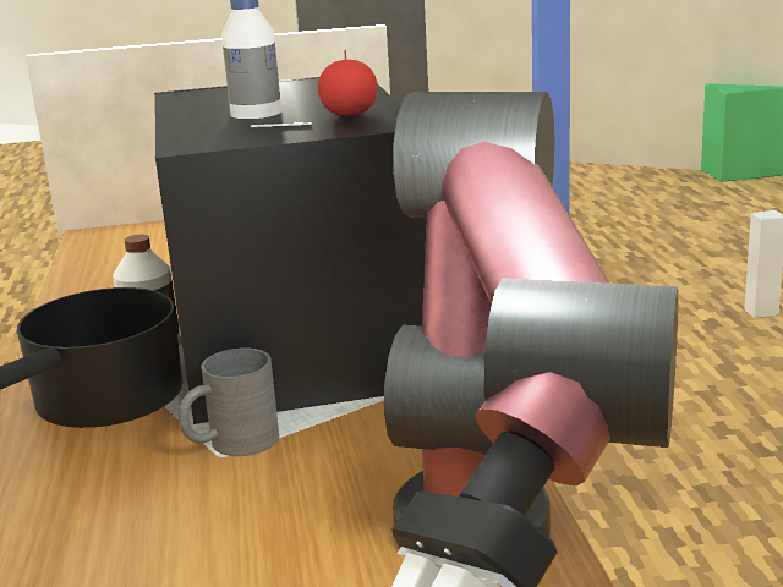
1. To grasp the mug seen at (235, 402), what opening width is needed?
Around 0.093 metres, I'd say.
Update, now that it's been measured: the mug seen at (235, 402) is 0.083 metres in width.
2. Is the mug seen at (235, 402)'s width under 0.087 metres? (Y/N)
Y.
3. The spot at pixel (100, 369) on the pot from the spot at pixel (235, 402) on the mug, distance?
I get 0.153 metres.
